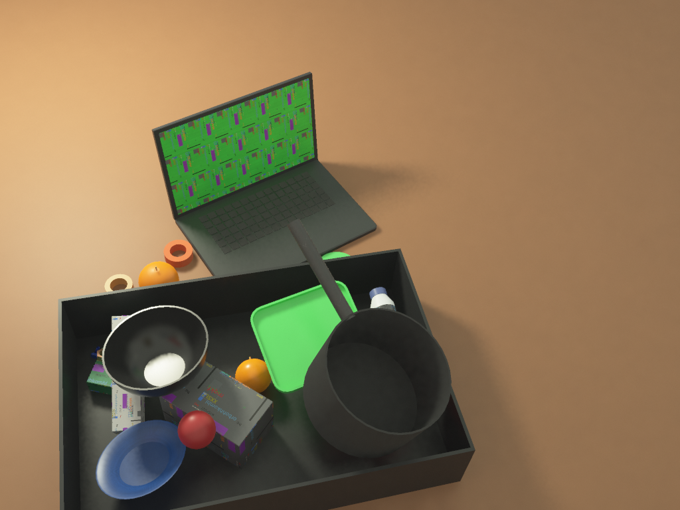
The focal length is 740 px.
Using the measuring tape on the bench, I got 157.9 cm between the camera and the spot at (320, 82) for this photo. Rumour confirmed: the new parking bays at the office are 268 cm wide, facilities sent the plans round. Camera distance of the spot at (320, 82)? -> 157.9 cm
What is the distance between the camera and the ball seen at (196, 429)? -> 94.2 cm
